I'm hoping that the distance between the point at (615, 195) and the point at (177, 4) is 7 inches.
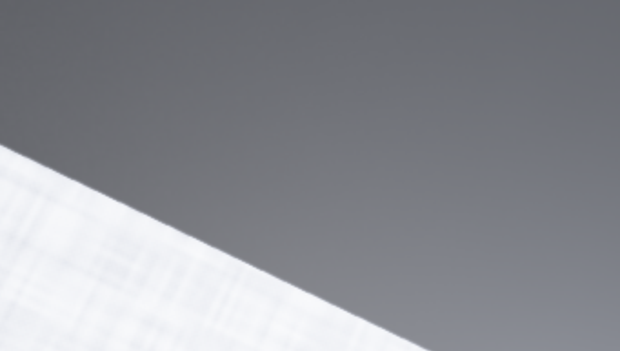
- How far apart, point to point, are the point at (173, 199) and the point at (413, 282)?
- about 3.6 inches
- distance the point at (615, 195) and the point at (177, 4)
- about 7.3 inches
